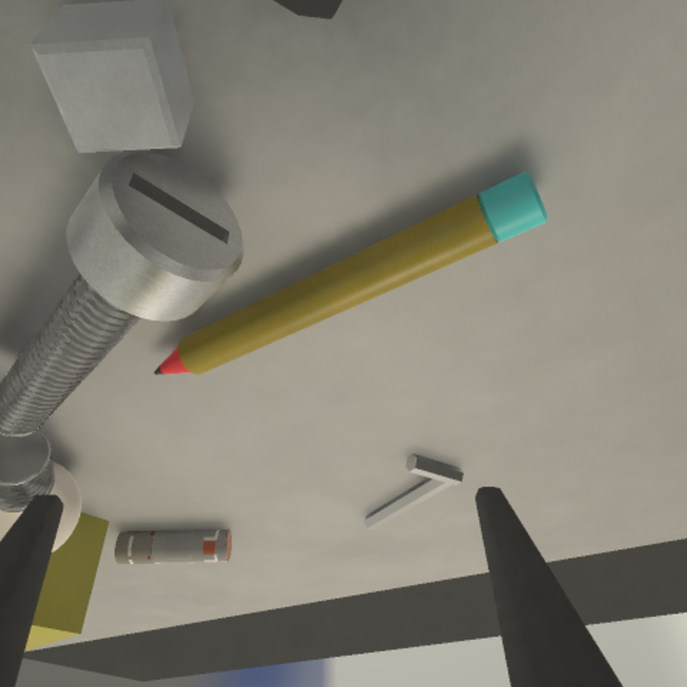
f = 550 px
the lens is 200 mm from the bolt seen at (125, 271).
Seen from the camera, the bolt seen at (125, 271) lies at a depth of 200 mm.
